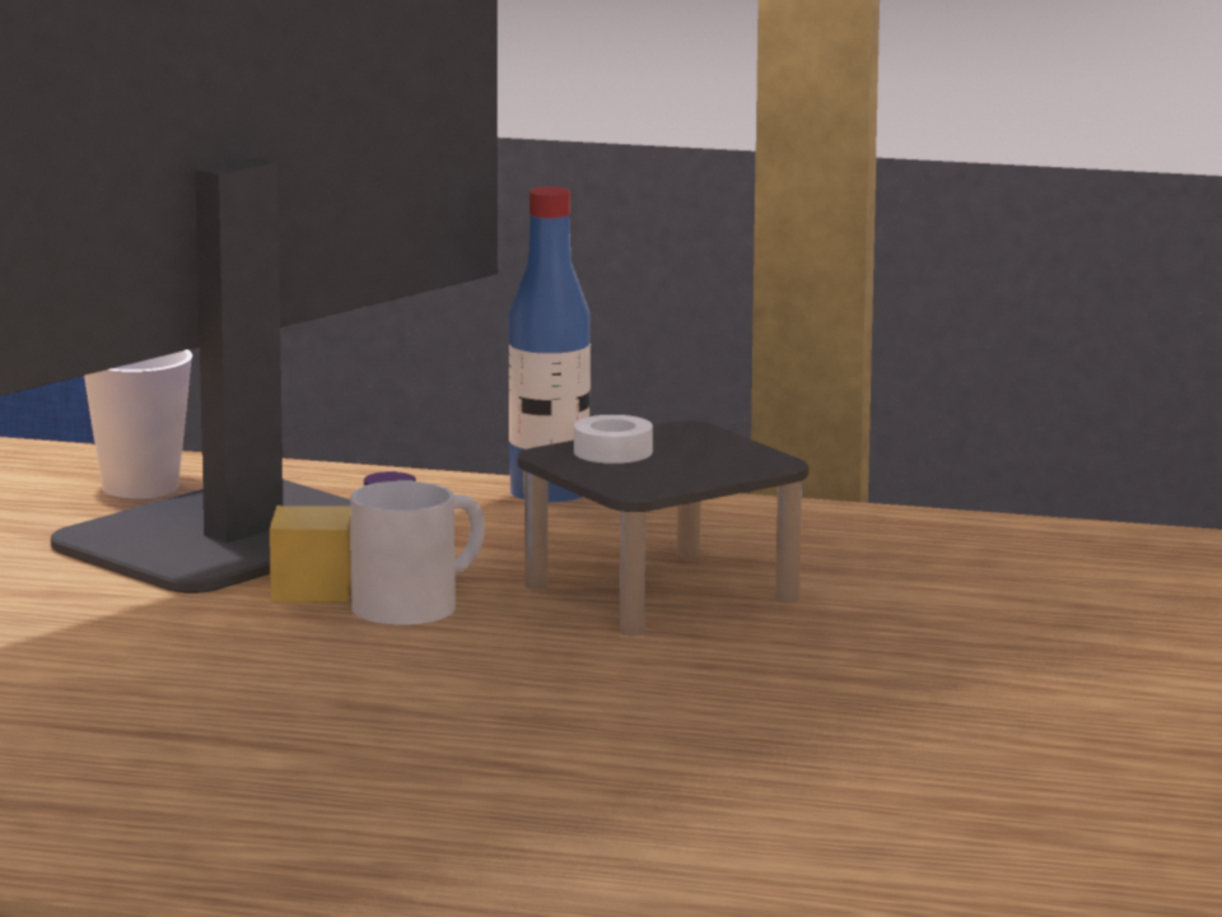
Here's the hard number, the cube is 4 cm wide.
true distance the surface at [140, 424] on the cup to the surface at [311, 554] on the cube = 20 cm.
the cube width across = 4 cm.
